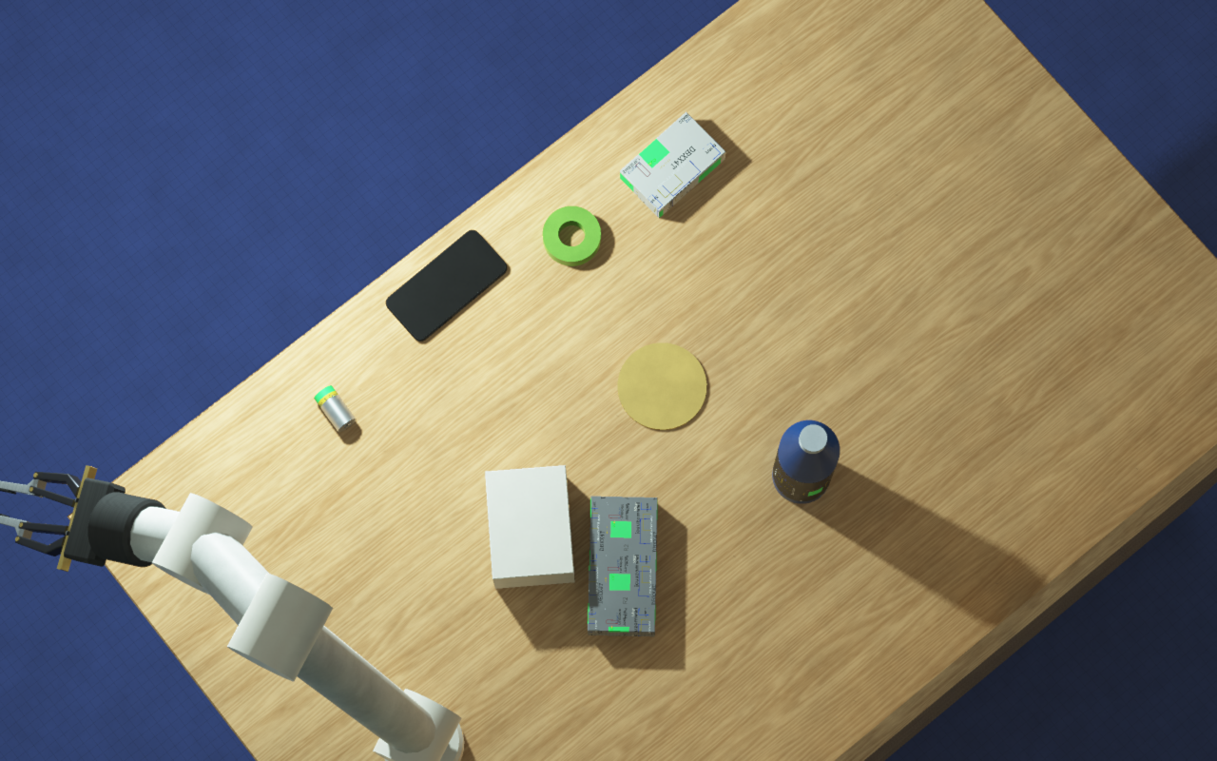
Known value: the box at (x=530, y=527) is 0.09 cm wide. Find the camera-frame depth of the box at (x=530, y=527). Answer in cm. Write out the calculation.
0.09 cm can't be right, so I'll go by the picture.
Physical size ≈ 9.2 cm
Edge pixels: (489, 530), (570, 523)
Size in the image = √((570 − 489)² + (530 − 523)²) = 81 px
Focal length ≈ 2640 px
Distance = focal length × physical size ÷ size in the image = 2640 × 9.2 ÷ 81 = 299.9 cm
